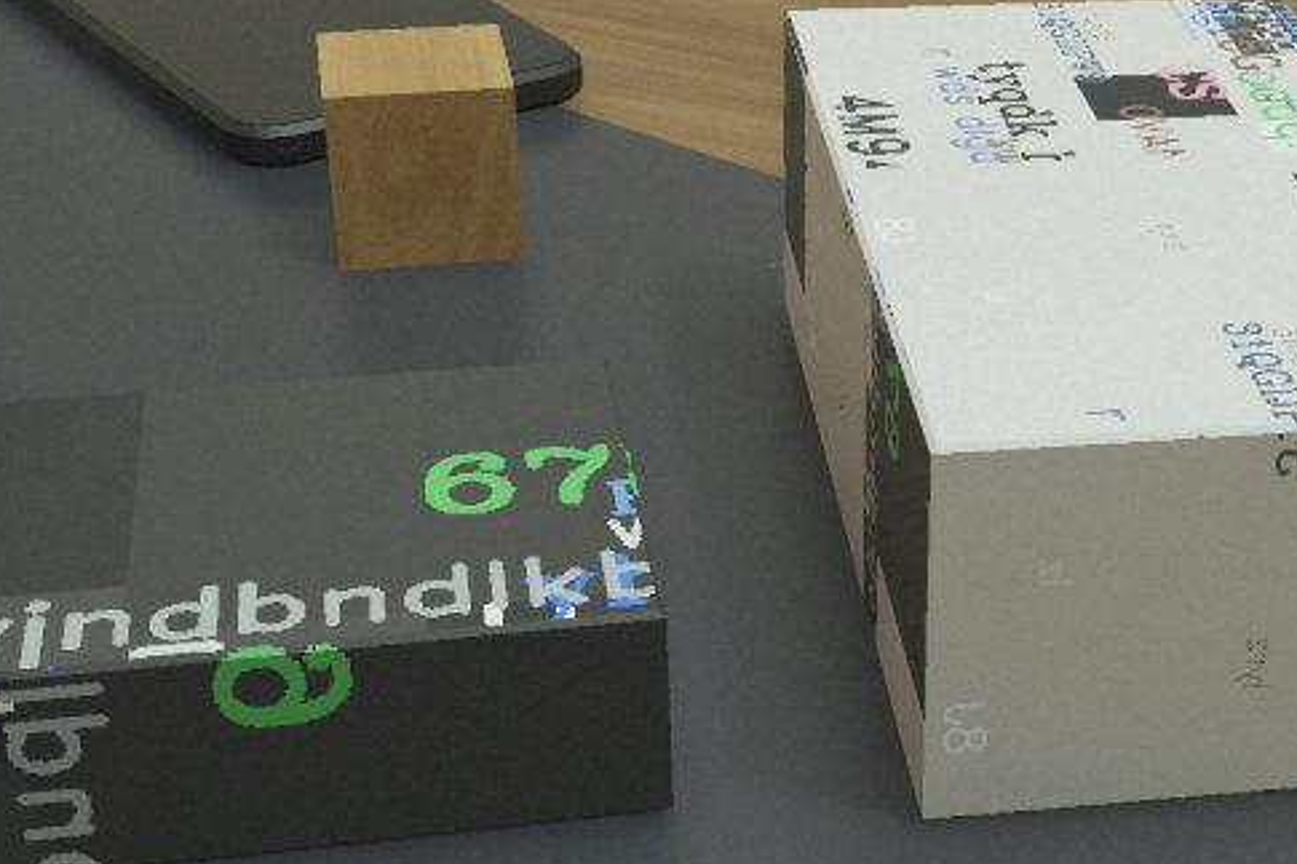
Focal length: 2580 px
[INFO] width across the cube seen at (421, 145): 3 centimetres
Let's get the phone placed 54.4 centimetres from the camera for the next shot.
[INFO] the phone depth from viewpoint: 51.9 centimetres
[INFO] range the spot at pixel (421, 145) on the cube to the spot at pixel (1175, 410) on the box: 18.4 centimetres
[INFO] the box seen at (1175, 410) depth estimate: 28.9 centimetres
